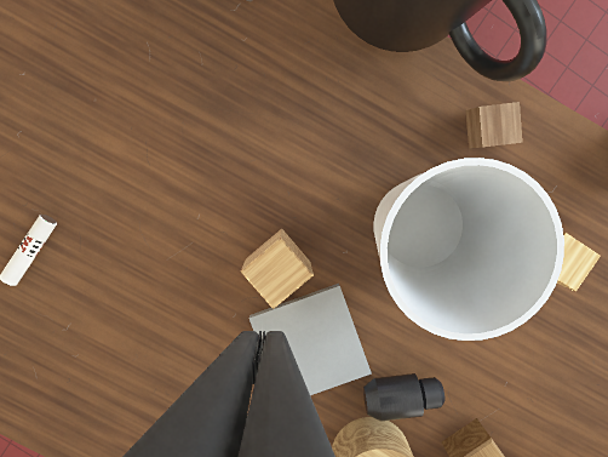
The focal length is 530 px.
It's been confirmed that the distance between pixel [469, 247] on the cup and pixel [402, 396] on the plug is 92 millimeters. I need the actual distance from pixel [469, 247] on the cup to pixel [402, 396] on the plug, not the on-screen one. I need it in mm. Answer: 92 millimeters.
